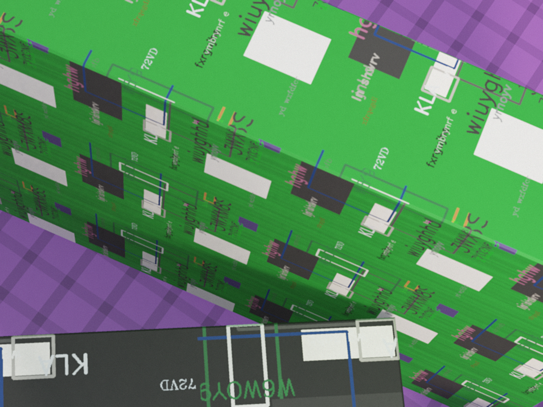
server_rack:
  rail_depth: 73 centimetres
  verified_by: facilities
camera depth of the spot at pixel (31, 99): 43 centimetres.
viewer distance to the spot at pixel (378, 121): 39 centimetres.
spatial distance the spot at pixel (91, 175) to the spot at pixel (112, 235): 6 centimetres.
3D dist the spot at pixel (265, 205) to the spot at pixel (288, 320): 12 centimetres.
